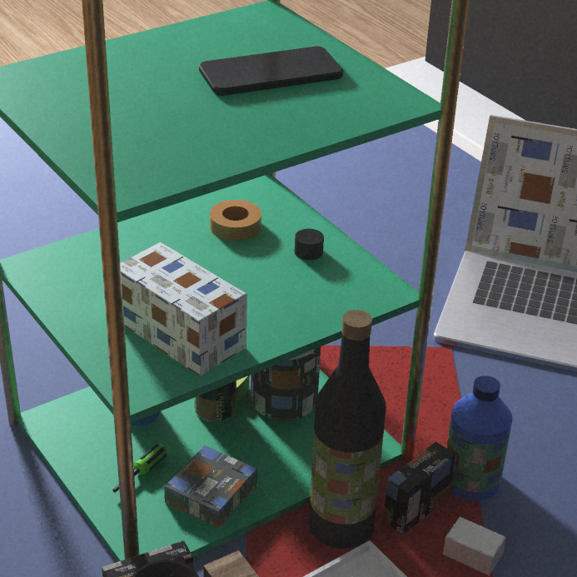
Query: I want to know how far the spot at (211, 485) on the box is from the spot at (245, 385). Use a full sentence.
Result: A string stretched from the spot at (211, 485) on the box to the spot at (245, 385) would measure 20 cm.
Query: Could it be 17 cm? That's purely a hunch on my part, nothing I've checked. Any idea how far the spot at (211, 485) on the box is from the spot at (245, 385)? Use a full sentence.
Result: A straight line from the spot at (211, 485) on the box to the spot at (245, 385) would be 20 cm long.
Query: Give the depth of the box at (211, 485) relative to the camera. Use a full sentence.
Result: The scene depth at the box at (211, 485) is 143 cm.
